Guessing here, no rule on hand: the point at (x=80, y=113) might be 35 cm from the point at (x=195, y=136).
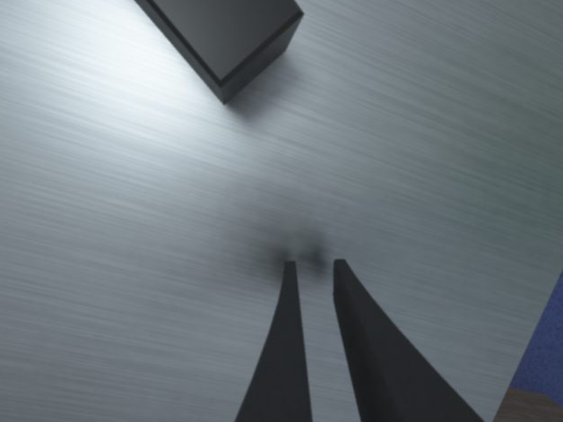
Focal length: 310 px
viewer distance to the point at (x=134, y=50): 10 cm
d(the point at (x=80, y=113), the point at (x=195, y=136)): 4 cm
